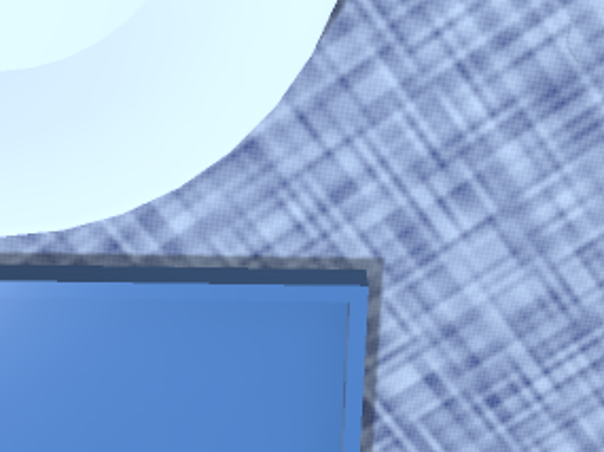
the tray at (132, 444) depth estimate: 39.3 centimeters
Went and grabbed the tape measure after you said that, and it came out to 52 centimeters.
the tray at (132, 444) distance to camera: 52 centimeters
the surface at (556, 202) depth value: 48.6 centimeters
